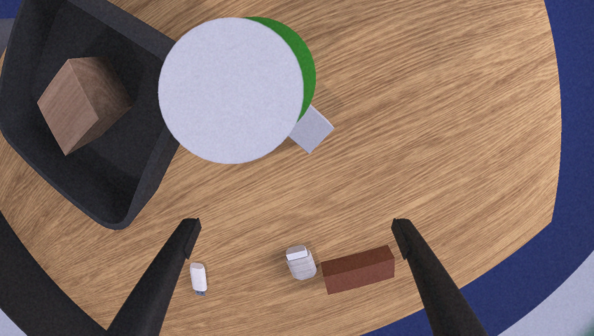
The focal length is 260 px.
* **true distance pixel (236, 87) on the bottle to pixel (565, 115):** 2.432 metres
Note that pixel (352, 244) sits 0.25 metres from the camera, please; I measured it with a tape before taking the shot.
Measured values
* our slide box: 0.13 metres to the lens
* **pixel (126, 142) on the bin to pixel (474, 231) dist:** 0.391 metres
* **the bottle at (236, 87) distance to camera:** 0.047 metres
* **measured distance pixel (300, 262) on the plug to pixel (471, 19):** 0.282 metres
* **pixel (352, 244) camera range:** 0.25 metres
